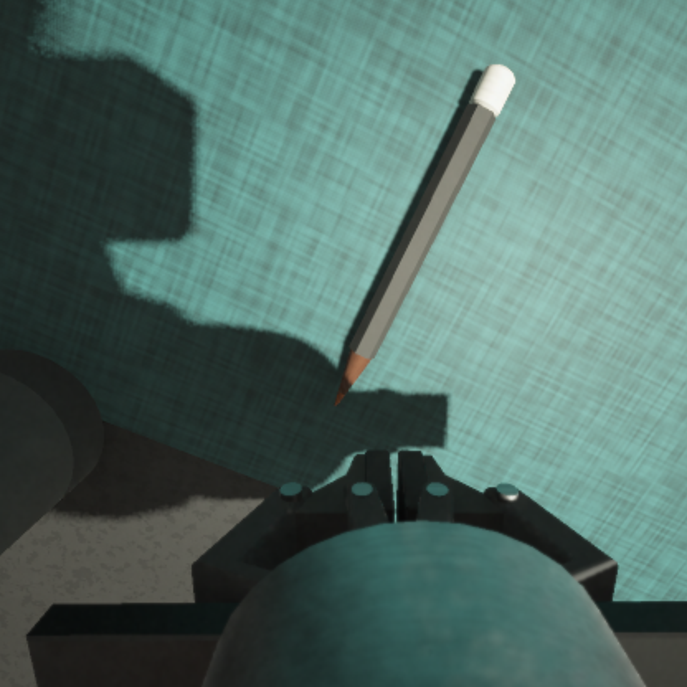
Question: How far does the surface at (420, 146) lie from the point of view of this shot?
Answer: Somewhere near 11.3 centimeters.

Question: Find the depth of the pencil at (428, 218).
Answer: 11 centimeters.

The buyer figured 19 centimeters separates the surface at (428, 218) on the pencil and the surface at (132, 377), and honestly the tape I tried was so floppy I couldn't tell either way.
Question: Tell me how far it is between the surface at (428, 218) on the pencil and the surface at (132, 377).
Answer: Somewhere around 10.7 centimeters.

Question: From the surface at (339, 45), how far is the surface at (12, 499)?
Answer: Somewhere around 14.4 centimeters.

